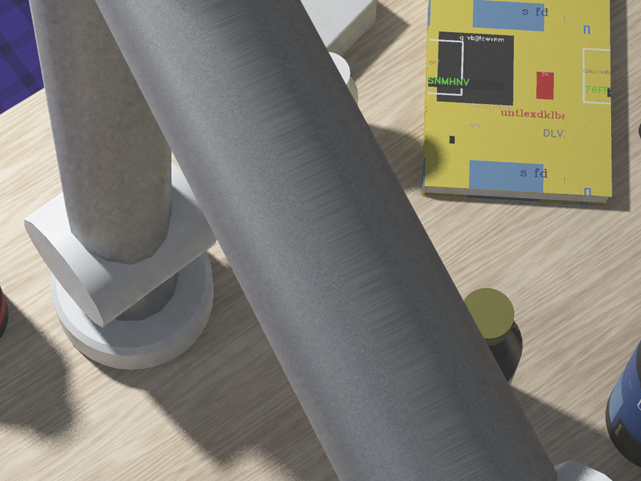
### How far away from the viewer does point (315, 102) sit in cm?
54.2

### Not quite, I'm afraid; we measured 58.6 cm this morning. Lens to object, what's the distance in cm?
58.6

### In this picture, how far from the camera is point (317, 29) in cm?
128.7

